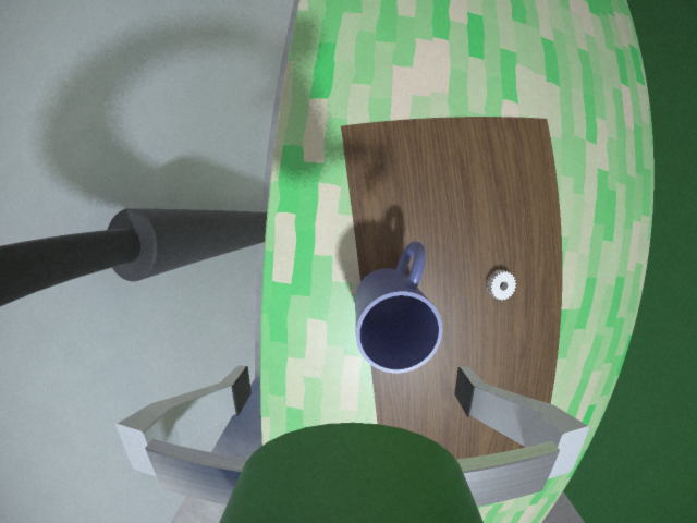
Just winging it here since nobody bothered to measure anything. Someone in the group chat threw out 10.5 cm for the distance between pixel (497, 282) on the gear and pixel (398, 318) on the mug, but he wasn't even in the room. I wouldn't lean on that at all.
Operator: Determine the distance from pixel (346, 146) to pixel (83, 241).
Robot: 28.4 cm.
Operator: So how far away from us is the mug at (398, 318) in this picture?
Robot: 33.8 cm.
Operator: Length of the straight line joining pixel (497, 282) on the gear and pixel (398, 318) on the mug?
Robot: 11.8 cm.
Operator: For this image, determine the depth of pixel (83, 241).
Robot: 22 cm.
